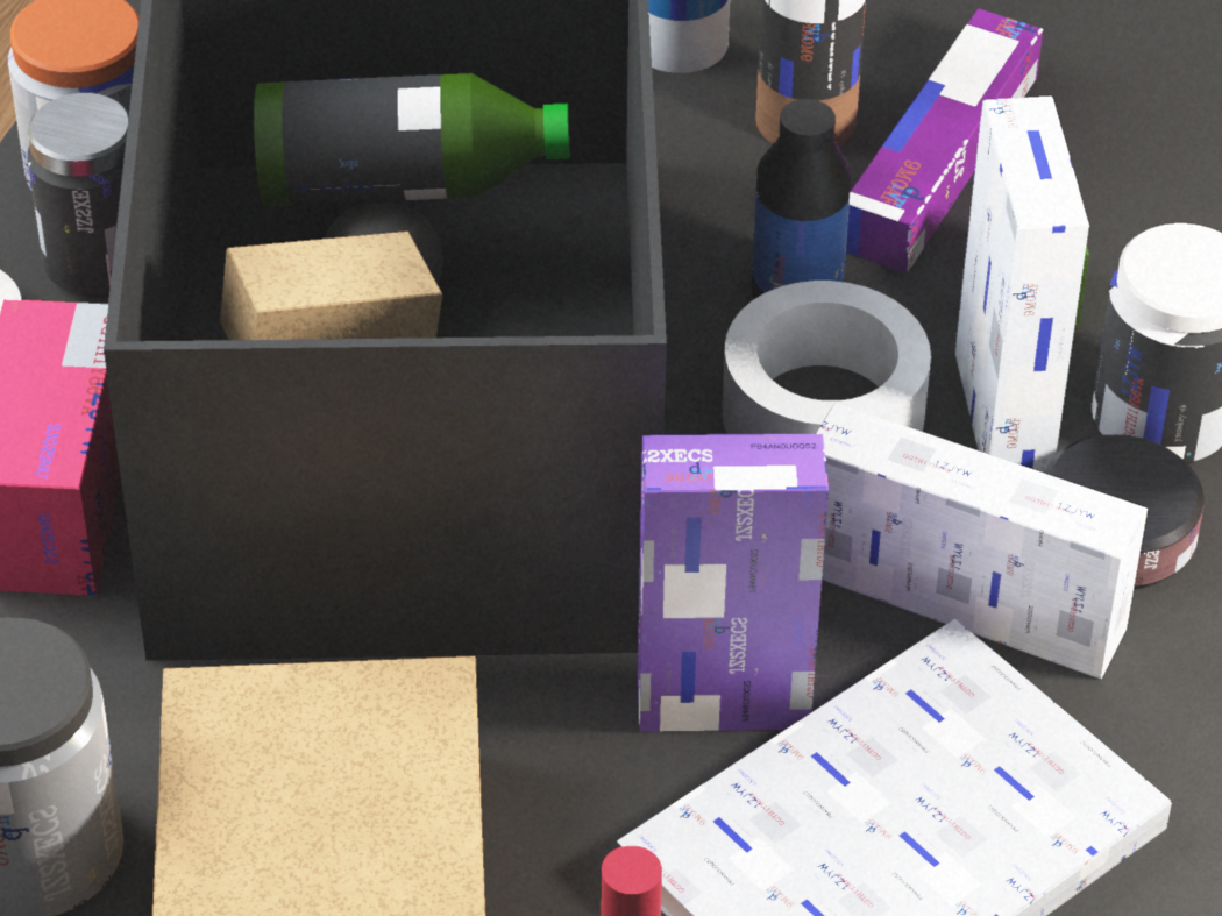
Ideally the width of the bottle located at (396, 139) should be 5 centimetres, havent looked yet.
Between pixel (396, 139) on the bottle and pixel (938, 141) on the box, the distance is 33 centimetres.
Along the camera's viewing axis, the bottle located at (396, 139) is 186 centimetres out.
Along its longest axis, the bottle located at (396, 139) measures 17 centimetres.
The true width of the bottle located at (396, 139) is 7 centimetres.
